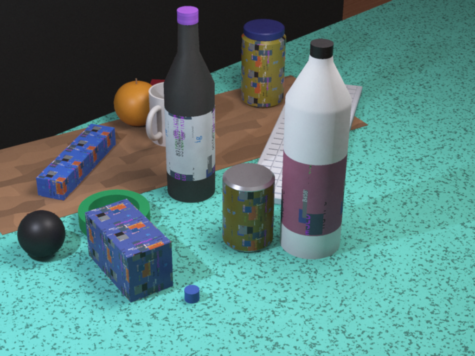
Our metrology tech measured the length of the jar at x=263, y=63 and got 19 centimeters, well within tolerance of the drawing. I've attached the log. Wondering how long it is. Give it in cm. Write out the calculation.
Actual span = 19.0 cm (from the question)
No estimate is needed, so the answer is 19.0 cm.
